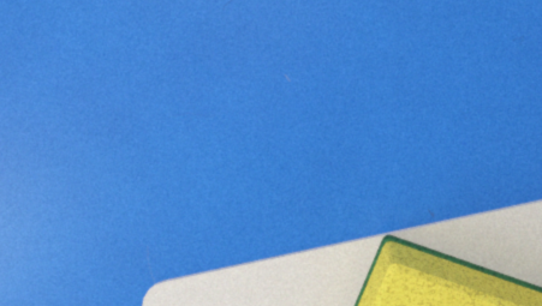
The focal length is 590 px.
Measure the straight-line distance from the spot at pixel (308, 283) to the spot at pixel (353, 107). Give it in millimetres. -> 77
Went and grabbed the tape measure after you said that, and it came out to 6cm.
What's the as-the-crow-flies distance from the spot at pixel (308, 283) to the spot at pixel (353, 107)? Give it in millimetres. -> 60
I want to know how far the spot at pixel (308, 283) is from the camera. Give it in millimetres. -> 191
